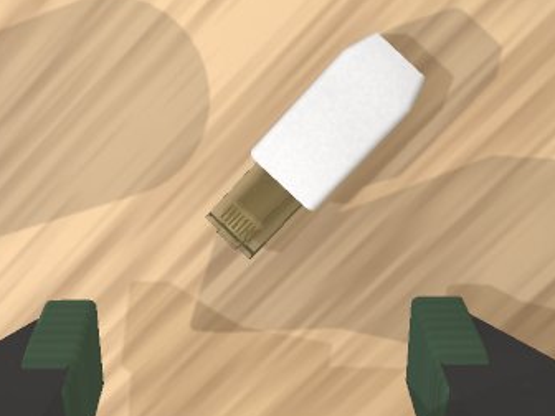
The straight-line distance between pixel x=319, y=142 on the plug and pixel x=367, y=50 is 1.8 cm.
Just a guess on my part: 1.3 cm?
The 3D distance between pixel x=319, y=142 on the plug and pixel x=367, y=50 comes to 1.8 cm.
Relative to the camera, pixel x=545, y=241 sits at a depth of 16.2 cm.
